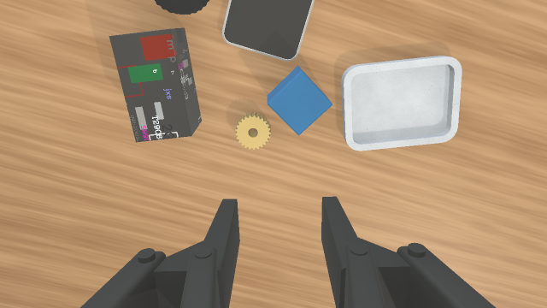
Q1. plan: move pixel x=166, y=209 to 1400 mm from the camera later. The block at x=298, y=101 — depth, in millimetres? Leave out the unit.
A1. 303

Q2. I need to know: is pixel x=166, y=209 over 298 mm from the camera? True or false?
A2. true

